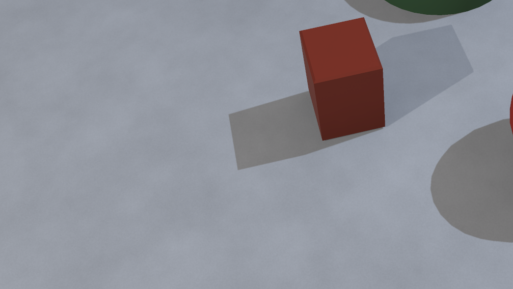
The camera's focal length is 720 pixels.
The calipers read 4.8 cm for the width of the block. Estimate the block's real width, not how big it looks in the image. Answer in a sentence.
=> The width across the block works out to 4.8 cm.
